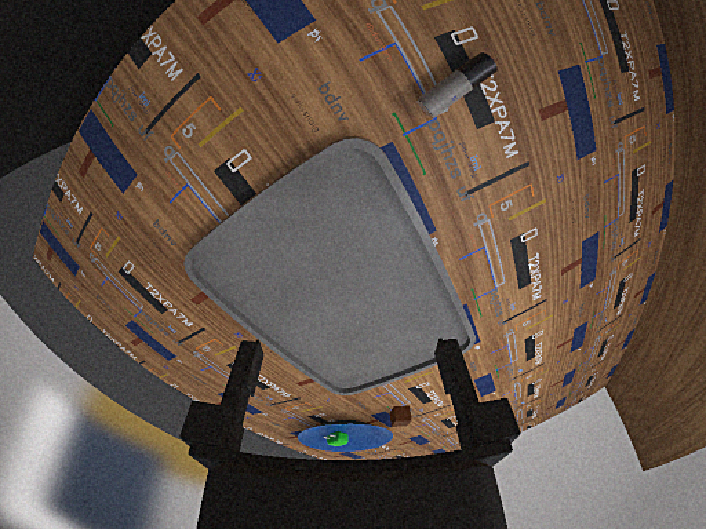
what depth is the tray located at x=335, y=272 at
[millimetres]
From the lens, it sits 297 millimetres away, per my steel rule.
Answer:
297 millimetres
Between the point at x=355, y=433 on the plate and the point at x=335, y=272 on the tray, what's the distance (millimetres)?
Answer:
495 millimetres
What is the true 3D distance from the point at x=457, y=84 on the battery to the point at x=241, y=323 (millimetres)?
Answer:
346 millimetres
